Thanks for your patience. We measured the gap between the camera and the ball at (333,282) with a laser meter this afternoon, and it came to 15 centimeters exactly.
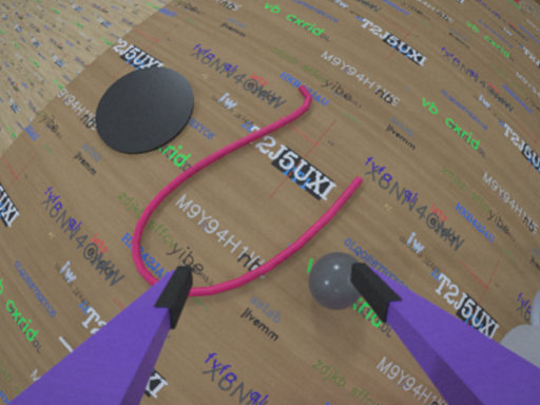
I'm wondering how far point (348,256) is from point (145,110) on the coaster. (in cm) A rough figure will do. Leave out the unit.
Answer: 16
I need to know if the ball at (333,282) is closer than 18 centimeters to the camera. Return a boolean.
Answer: True
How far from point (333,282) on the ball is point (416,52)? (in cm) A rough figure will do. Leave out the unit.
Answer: 22
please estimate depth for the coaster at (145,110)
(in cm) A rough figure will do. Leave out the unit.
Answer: 20
